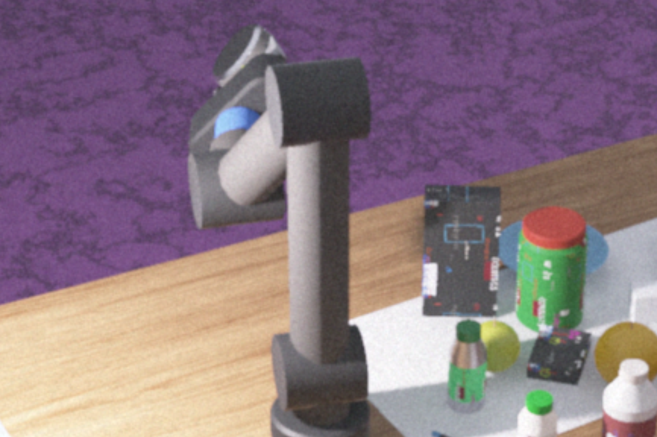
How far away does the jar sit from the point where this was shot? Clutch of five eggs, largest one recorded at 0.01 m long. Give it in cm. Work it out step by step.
True size ≈ 14.2 cm
Edge pixels: (549, 326), (555, 206)
Size in pixels = √((555 - 549)² + (326 - 206)²) = 120 px
Focal length ≈ 2520 px
Depth = focal length · true size / size in pixels = 2520 · 14.2 / 120 = 298.2 cm
